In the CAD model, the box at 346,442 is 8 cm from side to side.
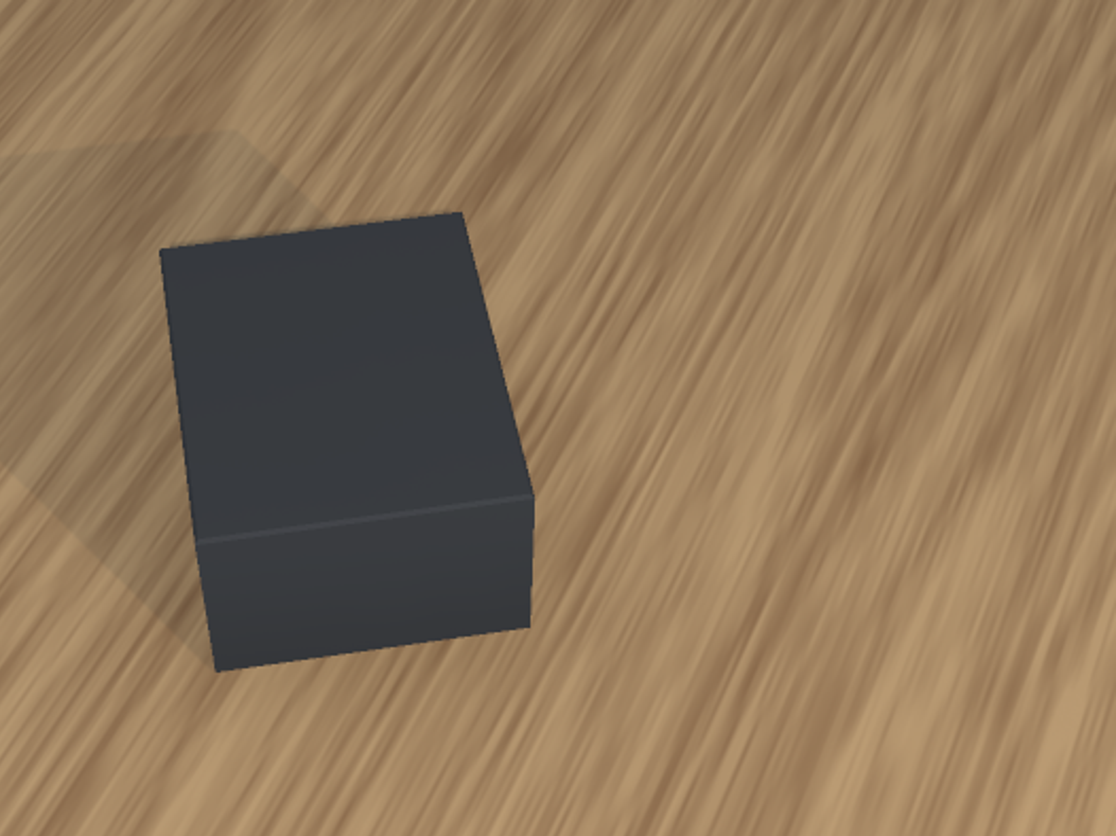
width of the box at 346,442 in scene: 8 cm.
